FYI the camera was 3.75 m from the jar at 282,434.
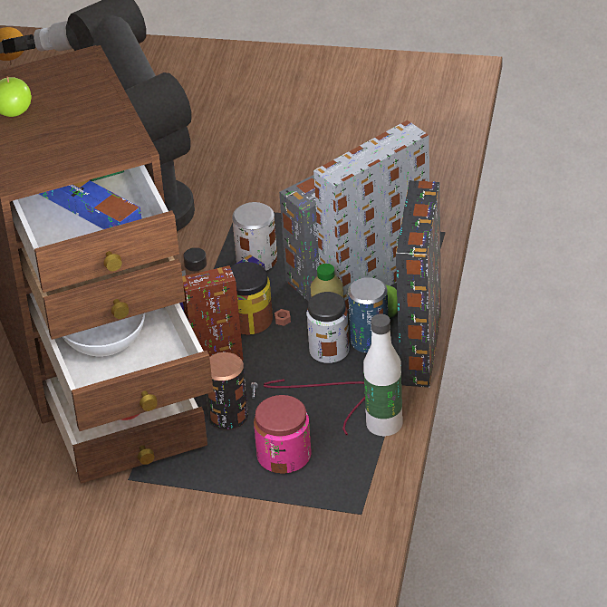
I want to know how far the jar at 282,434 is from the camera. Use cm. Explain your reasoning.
Depth ≈ 375.0 cm (as stated)
Answer: 375.0 cm
